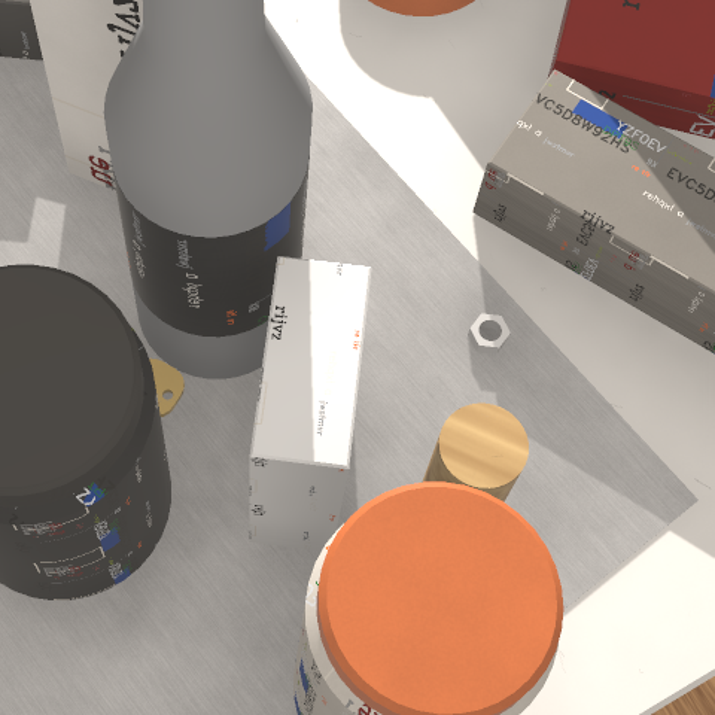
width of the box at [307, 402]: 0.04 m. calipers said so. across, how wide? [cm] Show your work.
True span: about 4.0 cm, as given
So the width is 4.0 cm.
